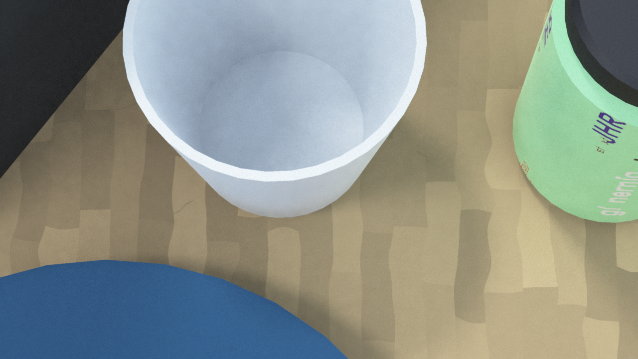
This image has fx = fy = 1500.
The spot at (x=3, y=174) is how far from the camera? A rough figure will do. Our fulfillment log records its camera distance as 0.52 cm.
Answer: I think there's been a mix-up: it looks like 0.52 m, not 0.52 cm.
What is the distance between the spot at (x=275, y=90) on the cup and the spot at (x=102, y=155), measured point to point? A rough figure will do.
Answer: 0.06 m
